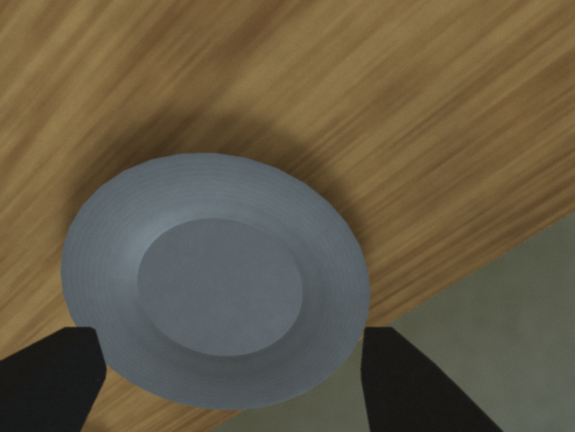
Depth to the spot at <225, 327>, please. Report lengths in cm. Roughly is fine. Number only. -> 22
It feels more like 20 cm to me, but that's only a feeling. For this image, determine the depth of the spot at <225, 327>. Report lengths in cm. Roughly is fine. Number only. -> 22
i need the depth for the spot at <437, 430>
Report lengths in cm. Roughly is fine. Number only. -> 5
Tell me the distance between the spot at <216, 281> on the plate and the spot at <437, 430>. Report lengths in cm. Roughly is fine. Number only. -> 16
